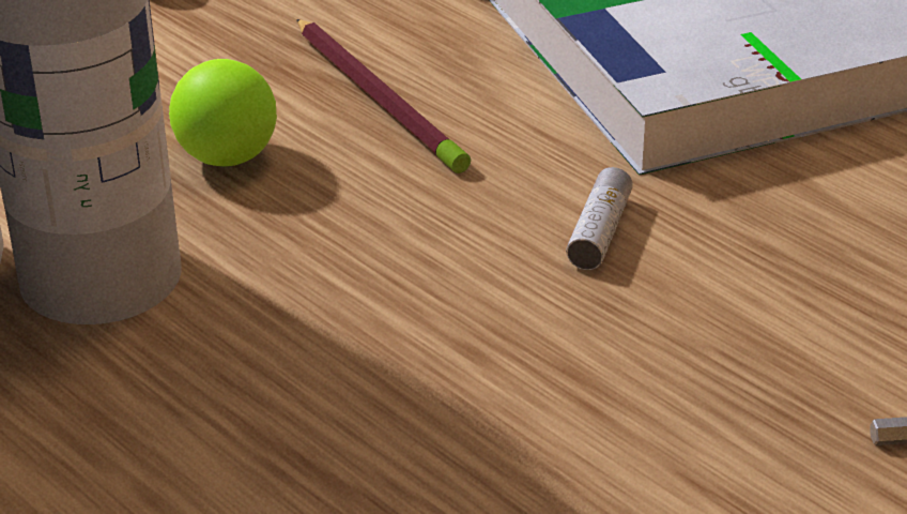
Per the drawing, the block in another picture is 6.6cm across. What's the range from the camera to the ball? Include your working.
Physical size ≈ 4.2 cm
Edges: (175, 136), (270, 89)
Apparent size = √((270 - 175)² + (136 - 89)²) = 106 px
Focal length ≈ 1840 px
Depth = focal length · physical size / apparent size = 1840 · 4.2 / 106 = 72.9 cm
